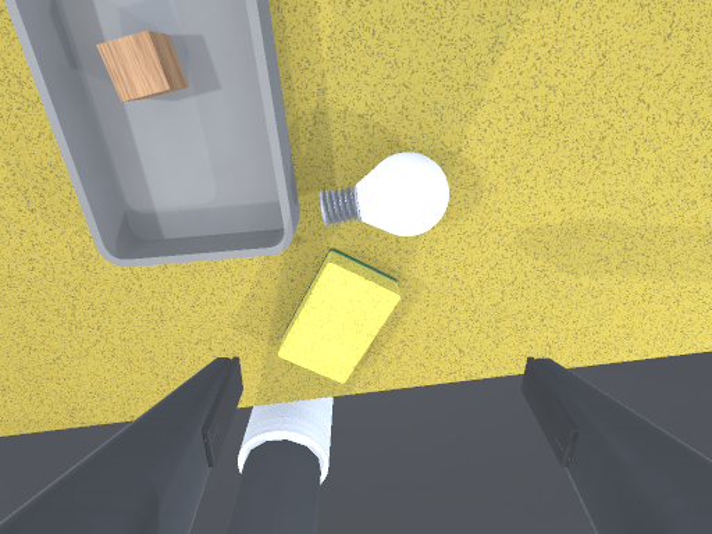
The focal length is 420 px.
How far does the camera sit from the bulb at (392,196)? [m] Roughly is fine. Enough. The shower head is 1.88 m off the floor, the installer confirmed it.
0.27
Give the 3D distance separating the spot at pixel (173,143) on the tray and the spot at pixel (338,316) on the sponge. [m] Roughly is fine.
0.18
